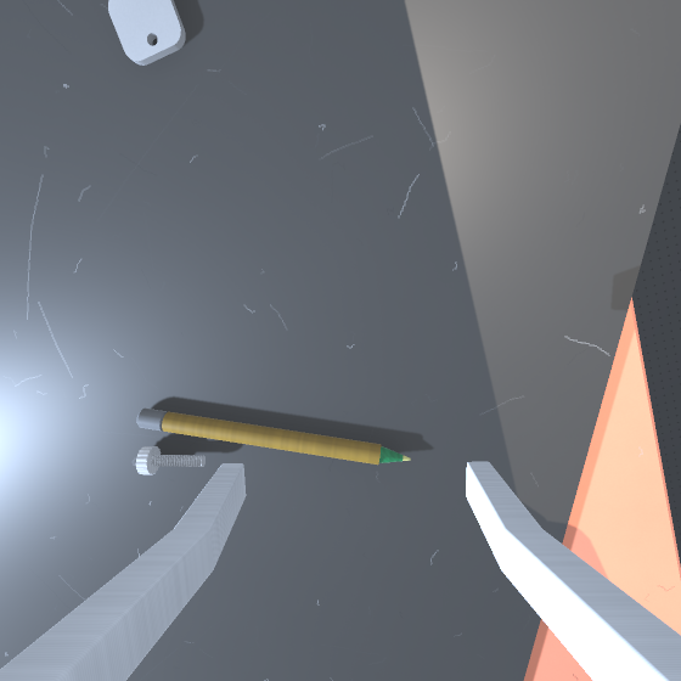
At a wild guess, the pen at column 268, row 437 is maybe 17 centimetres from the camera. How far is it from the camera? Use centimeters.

17.2 centimetres

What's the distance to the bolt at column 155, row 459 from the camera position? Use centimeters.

18 centimetres

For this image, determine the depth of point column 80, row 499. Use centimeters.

19.7 centimetres

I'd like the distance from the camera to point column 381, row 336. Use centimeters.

16.7 centimetres

